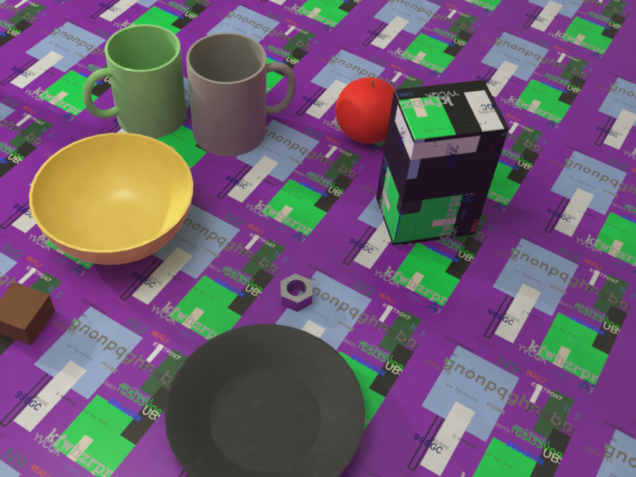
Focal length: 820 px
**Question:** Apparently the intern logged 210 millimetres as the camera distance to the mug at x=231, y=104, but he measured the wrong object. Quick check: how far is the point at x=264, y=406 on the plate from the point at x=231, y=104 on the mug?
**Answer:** About 342 millimetres.

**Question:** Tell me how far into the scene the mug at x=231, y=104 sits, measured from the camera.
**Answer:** About 917 millimetres.

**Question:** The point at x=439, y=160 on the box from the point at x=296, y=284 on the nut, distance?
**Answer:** About 195 millimetres.

